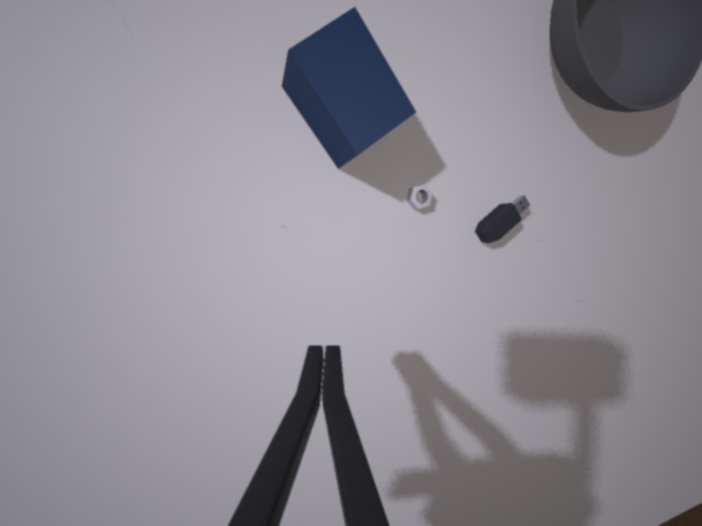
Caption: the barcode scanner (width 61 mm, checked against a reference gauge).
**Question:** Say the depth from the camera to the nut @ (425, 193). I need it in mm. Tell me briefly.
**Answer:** Approximately 197 mm.

